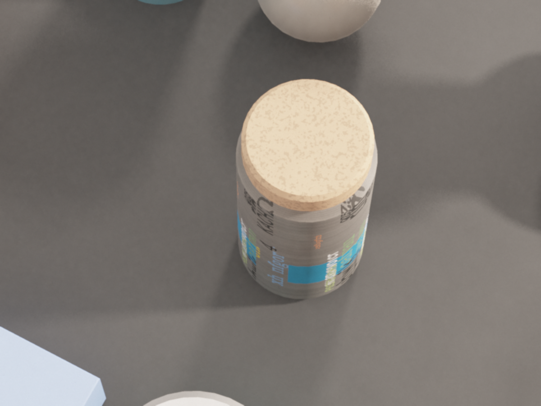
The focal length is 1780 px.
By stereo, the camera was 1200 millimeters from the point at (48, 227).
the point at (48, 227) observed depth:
1200 millimeters.
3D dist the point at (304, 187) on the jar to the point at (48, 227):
251 millimeters.
